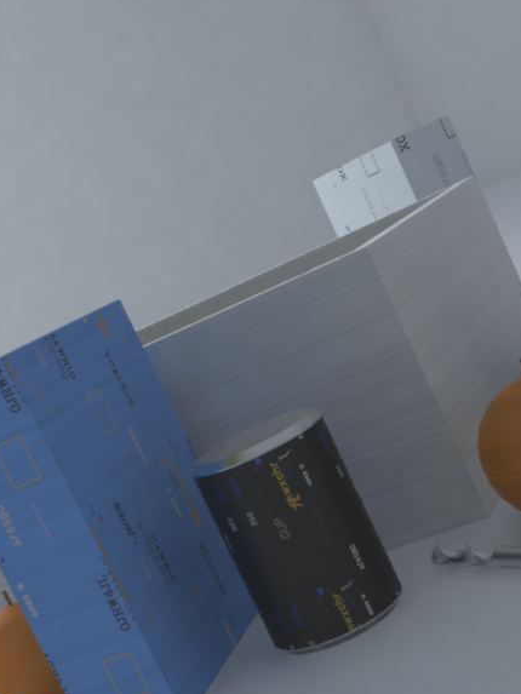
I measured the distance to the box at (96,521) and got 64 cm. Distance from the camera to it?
64 cm
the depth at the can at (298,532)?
64.3 cm
